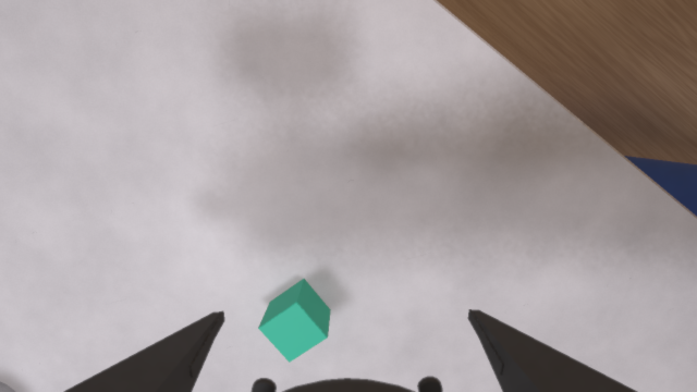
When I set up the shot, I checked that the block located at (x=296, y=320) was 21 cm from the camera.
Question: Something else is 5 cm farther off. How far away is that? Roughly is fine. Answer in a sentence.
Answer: That would be 26 cm.

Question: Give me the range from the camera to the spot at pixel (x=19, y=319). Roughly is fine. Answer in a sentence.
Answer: Measured from the camera, the spot at pixel (x=19, y=319) is 25 cm away.

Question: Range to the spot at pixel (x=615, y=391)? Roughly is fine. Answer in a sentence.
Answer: The spot at pixel (x=615, y=391) sits 8 cm from the camera.

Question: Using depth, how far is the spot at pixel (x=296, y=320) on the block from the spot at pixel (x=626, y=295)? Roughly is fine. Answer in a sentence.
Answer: The spot at pixel (x=296, y=320) on the block and the spot at pixel (x=626, y=295) are 25 cm apart.

